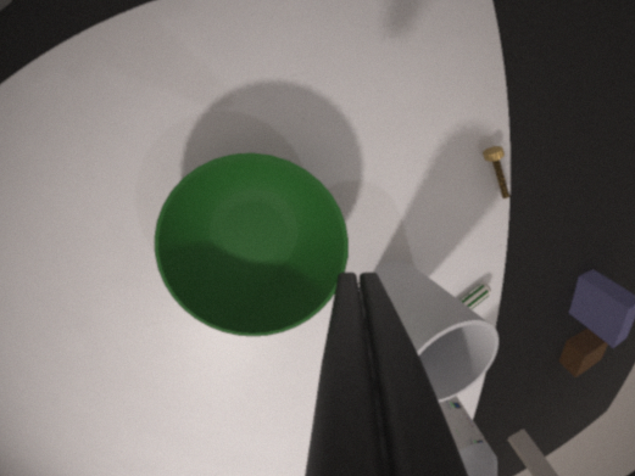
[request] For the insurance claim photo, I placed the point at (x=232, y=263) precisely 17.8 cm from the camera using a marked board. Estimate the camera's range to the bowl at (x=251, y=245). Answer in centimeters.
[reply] The camera is 17.7 cm from the bowl at (x=251, y=245).
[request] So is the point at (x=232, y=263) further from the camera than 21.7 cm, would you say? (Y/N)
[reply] N
